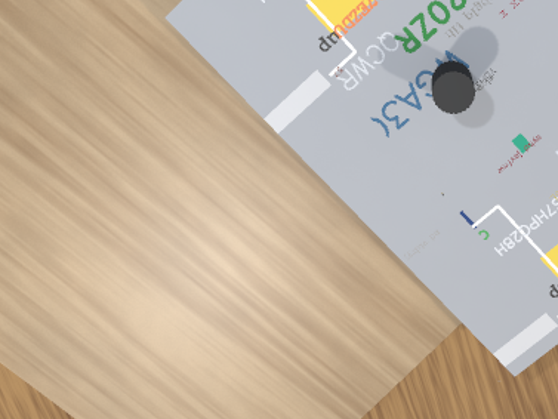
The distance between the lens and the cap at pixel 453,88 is 34.4 cm.
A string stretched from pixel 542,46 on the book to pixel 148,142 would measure 18.7 cm.
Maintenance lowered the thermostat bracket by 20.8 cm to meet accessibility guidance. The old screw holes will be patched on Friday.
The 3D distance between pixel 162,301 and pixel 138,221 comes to 4.3 cm.
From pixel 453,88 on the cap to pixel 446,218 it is 6.8 cm.
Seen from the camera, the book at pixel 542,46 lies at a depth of 35.7 cm.
